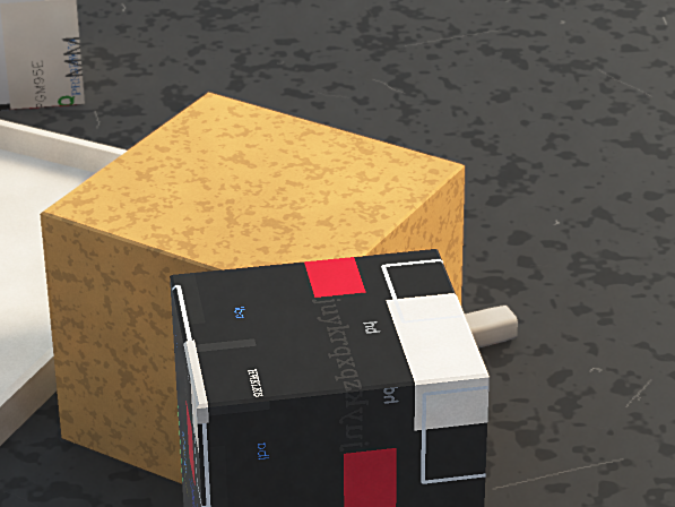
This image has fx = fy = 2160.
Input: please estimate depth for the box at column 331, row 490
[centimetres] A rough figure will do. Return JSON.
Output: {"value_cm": 58}
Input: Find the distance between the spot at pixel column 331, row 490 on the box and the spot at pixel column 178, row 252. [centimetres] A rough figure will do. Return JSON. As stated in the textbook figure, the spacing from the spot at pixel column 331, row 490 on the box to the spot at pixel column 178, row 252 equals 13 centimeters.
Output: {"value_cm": 13}
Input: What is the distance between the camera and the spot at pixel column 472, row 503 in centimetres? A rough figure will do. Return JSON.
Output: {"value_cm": 61}
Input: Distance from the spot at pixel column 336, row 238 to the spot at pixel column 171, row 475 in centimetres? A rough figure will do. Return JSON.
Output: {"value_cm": 11}
